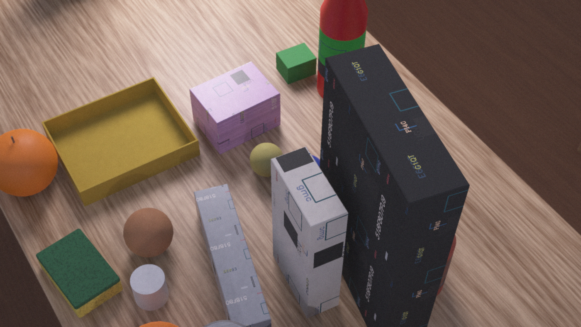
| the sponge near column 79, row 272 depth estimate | 0.88 metres |
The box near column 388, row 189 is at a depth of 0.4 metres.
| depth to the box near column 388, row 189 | 0.4 metres |
